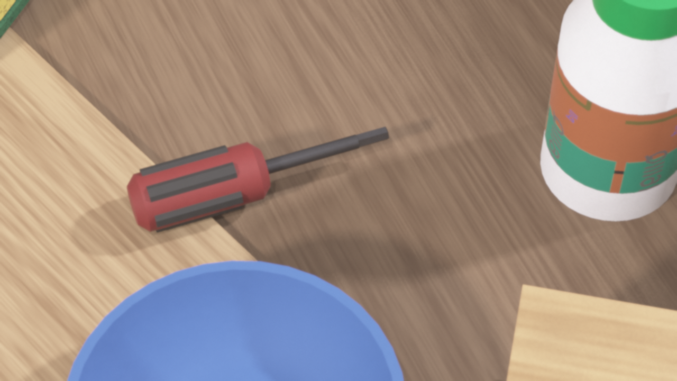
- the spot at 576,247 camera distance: 51 cm.
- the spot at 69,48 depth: 55 cm.
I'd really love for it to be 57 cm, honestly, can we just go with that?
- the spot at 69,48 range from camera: 55 cm.
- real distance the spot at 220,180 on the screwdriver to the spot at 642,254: 13 cm.
